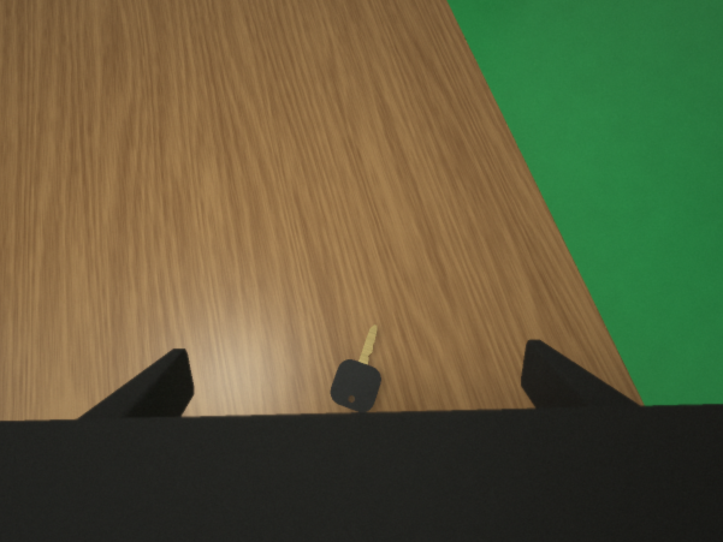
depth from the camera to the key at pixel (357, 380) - 22.8 cm
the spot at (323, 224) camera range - 26.5 cm
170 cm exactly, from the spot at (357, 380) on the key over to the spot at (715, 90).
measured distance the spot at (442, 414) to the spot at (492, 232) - 22.3 cm
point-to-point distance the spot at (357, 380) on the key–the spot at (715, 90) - 170 cm
